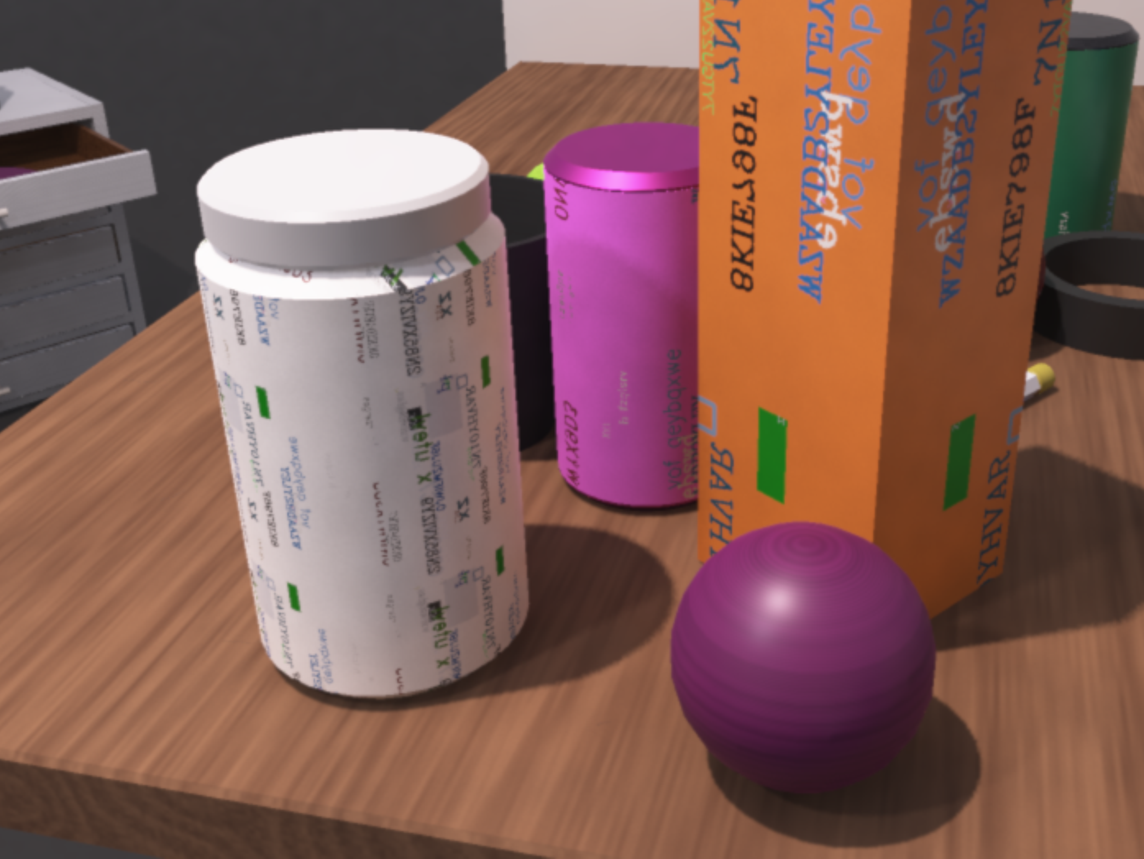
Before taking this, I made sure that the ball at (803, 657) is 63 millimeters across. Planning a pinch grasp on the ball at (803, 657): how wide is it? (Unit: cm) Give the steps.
Physical size ≈ 6.3 cm (from the question)
So the width is 6.3 cm.
